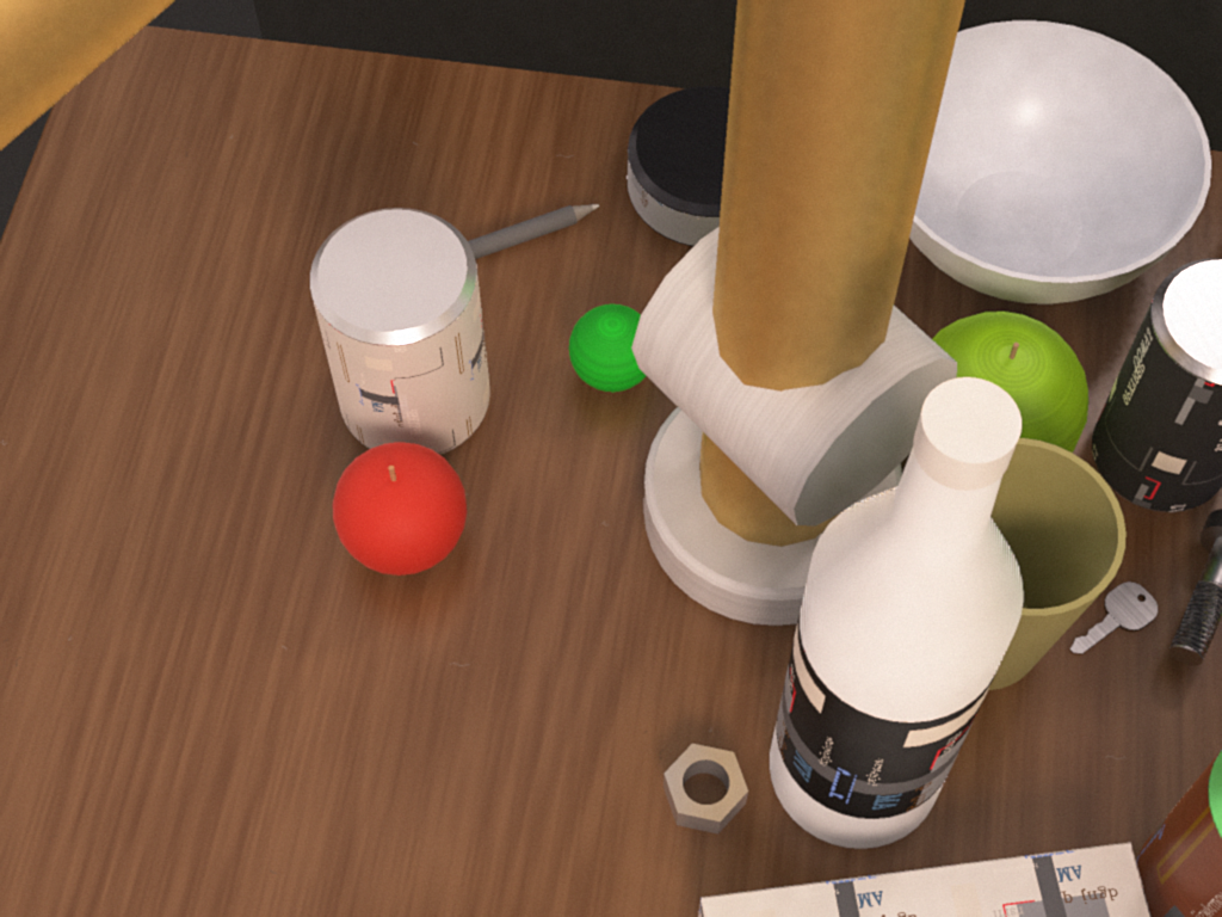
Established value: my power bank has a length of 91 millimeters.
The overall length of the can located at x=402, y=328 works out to 112 millimeters.
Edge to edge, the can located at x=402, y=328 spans 72 millimeters.
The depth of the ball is 874 millimeters.
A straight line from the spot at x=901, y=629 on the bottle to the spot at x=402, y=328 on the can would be 282 millimeters long.
